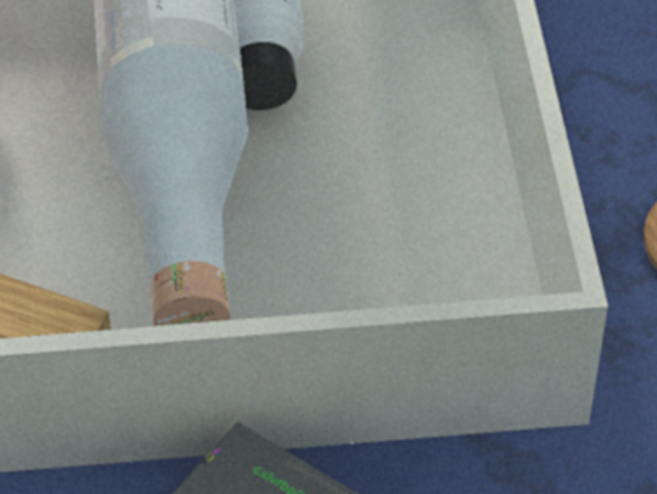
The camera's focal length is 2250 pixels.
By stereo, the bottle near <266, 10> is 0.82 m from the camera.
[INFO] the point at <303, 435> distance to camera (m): 0.738
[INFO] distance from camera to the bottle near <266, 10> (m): 0.82
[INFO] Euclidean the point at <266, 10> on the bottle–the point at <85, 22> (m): 0.084
